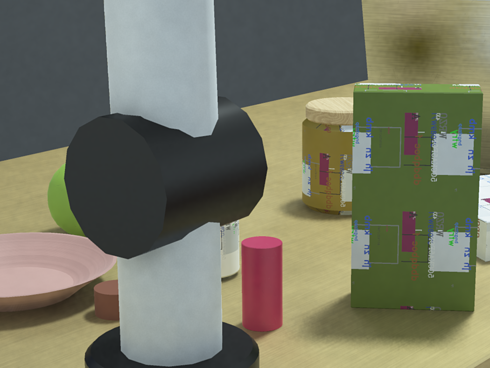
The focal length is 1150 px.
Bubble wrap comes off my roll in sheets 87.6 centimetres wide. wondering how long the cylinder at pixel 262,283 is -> 7.1 centimetres
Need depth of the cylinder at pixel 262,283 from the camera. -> 85 centimetres
